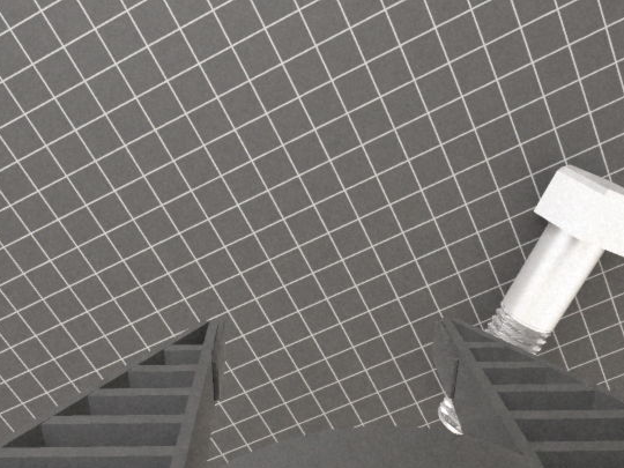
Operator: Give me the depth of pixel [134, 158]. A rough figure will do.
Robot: 21 centimeters
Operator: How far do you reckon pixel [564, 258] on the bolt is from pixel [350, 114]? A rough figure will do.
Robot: 8 centimeters
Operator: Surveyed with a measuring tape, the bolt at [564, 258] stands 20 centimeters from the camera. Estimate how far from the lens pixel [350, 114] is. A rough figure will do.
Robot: 20 centimeters
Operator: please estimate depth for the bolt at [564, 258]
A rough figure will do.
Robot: 20 centimeters
